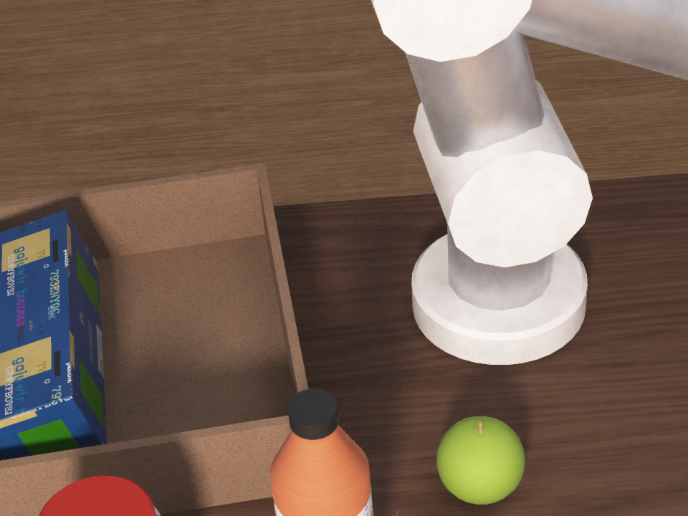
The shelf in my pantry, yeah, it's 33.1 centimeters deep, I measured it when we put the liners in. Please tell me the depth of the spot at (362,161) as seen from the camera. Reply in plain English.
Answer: Its depth is about 274.2 centimeters.
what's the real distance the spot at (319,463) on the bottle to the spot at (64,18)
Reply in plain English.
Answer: Somewhere around 243.5 centimeters.
